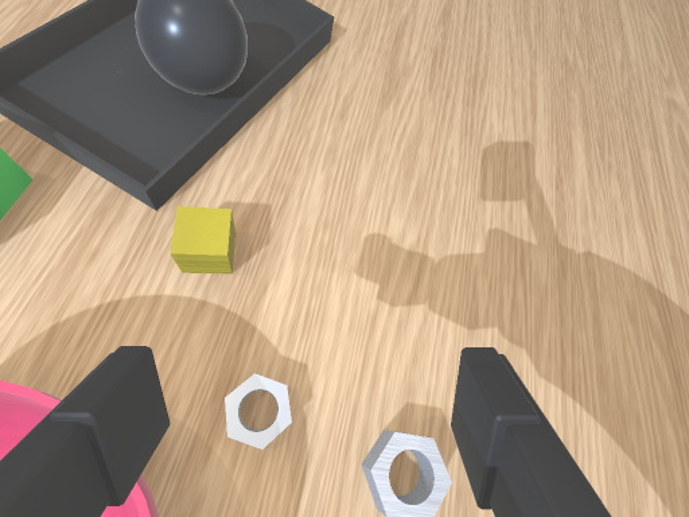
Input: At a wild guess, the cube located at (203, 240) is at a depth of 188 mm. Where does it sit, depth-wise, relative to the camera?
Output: The cube located at (203, 240) sits 196 mm from the camera.
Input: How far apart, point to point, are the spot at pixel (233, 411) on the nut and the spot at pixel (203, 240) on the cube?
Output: The spot at pixel (233, 411) on the nut and the spot at pixel (203, 240) on the cube are 93 mm apart.
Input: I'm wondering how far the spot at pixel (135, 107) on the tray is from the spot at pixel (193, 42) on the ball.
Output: Between the spot at pixel (193, 42) on the ball and the spot at pixel (135, 107) on the tray, the distance is 74 mm.
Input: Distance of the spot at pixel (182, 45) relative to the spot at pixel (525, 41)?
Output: The distance from the spot at pixel (525, 41) to the spot at pixel (182, 45) is 370 mm.
